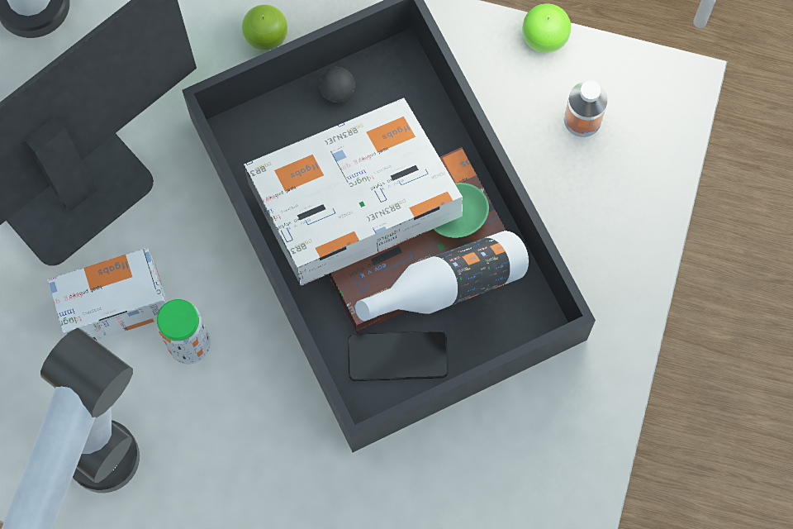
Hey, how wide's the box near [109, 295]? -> Approx. 0.16 metres
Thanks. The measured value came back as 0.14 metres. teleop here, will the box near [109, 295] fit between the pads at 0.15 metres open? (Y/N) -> Y
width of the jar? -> Approx. 0.05 metres
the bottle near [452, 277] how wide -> Approx. 0.06 metres
